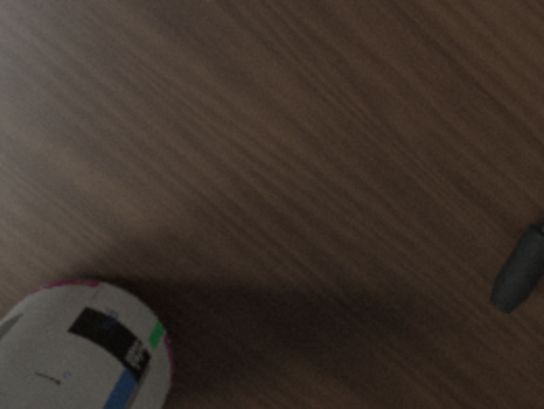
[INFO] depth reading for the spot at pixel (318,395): 29.9cm
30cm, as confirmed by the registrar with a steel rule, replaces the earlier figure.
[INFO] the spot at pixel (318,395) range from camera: 30cm
